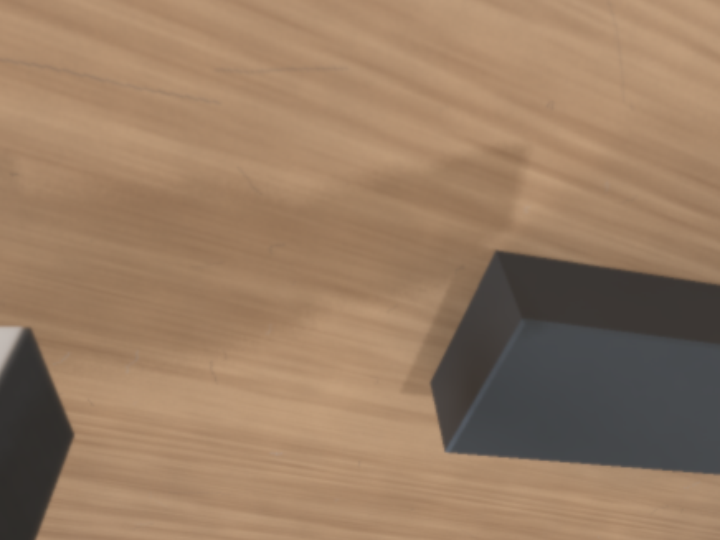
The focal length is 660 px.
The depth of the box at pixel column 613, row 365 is 14.9 centimetres.
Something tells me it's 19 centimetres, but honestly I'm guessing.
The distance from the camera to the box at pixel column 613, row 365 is 14.9 centimetres.
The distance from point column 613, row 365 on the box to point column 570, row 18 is 7.5 centimetres.
